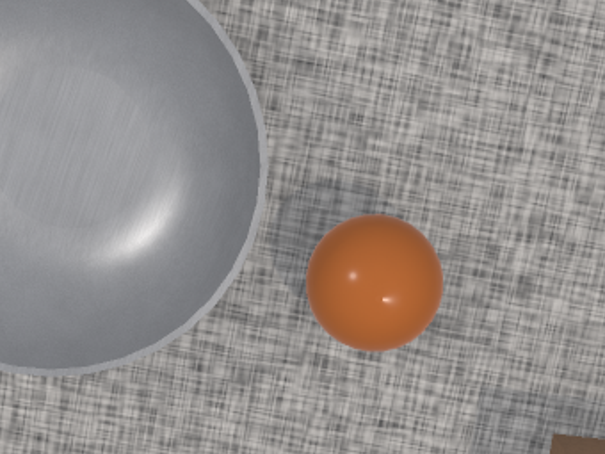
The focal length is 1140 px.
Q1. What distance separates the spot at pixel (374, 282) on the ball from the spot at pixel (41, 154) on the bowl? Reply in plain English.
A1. roughly 15.3 cm

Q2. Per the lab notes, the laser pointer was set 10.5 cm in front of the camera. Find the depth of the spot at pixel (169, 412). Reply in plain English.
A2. The camera is 50.8 cm from the spot at pixel (169, 412).

